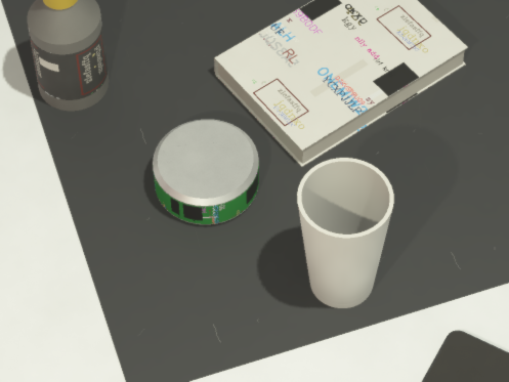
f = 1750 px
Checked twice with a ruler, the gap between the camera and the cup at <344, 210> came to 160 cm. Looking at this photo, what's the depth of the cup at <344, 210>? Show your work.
Depth ~ 160.0 cm (from the question)
There's nothing to calculate: the depth is 160.0 cm.
